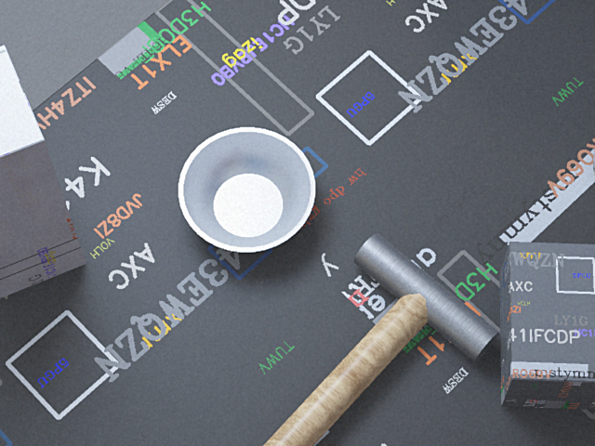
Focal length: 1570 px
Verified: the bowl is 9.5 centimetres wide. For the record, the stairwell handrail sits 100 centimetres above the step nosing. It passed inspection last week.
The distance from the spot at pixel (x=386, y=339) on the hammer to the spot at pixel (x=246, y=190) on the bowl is 15.7 centimetres.
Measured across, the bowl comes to 9.5 centimetres.
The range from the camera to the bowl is 113.6 centimetres.
